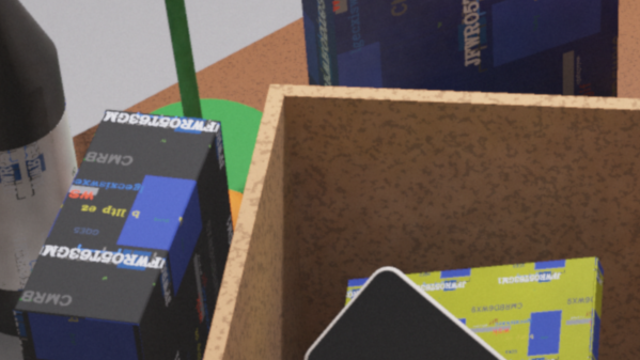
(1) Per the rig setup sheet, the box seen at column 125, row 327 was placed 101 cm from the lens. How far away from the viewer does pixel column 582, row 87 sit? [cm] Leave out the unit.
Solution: 134
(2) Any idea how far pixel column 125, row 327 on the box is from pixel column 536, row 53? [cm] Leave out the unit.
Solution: 38
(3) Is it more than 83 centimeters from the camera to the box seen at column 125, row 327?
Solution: Yes.
